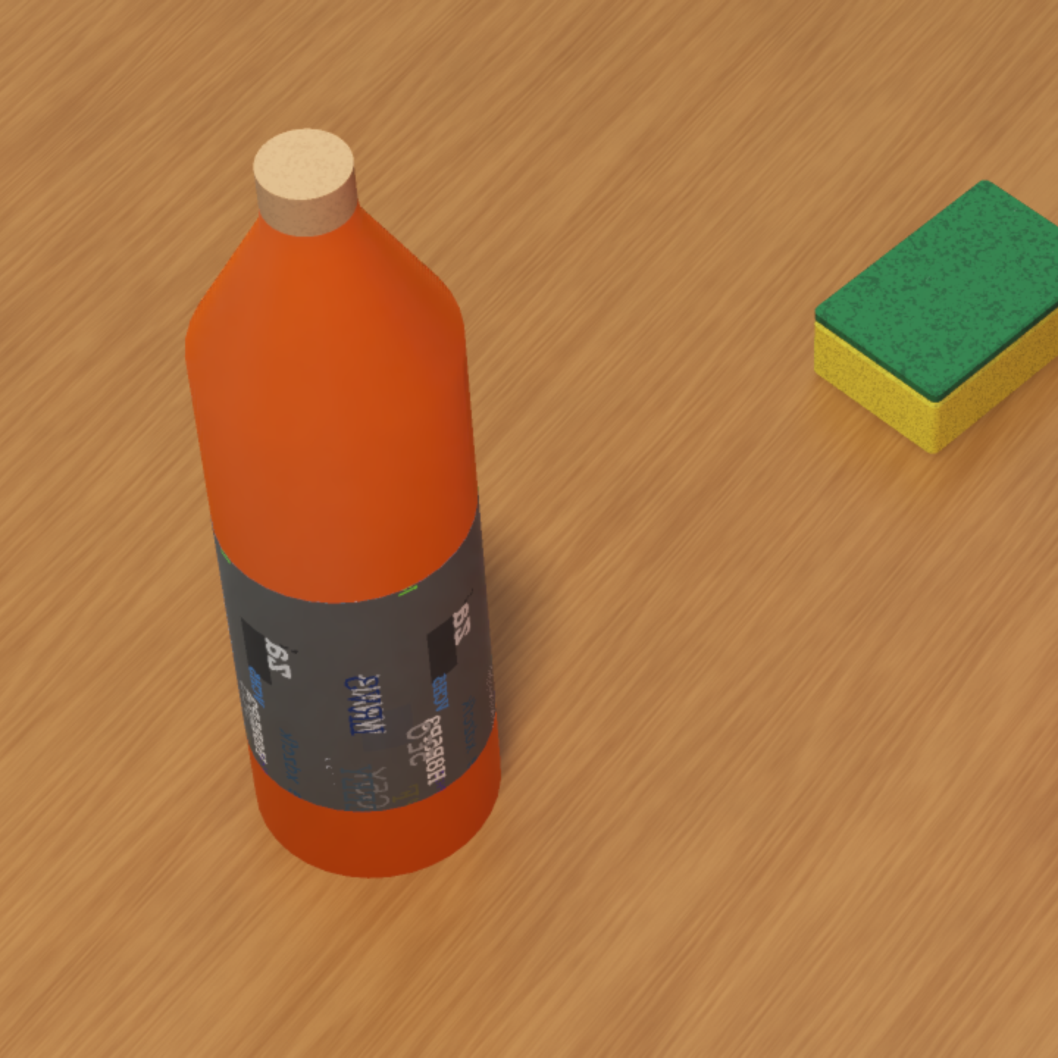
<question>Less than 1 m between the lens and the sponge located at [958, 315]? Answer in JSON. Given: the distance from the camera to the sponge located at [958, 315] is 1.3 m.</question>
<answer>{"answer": false}</answer>
